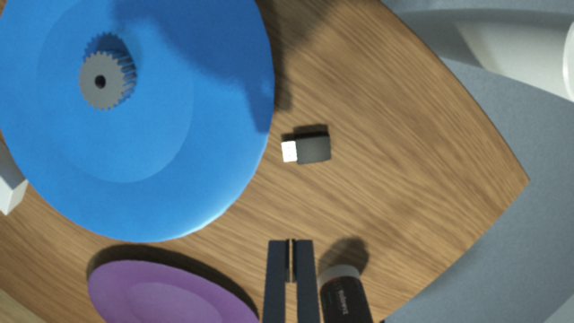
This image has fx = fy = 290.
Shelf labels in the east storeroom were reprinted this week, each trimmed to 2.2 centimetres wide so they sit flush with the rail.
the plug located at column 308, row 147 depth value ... 19.6 centimetres.
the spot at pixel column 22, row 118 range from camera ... 17.2 centimetres.
